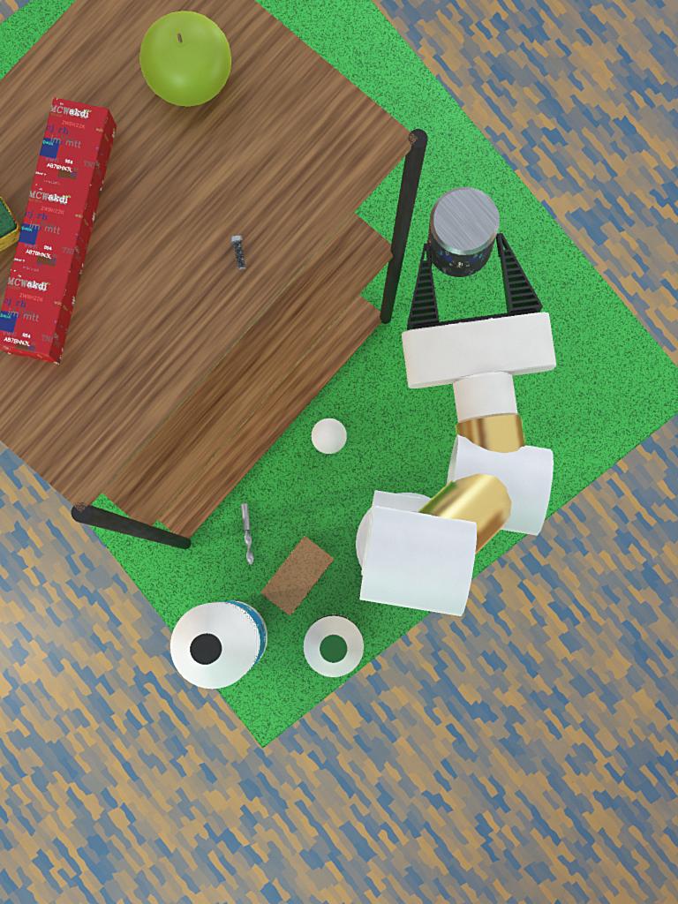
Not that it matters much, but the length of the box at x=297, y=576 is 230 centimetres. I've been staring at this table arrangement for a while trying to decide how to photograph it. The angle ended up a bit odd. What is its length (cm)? 230 centimetres can't be right. It looks like about 9 centimetres.
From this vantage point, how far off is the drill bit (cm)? 155 centimetres
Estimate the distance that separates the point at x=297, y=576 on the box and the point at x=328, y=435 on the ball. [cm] 17 centimetres
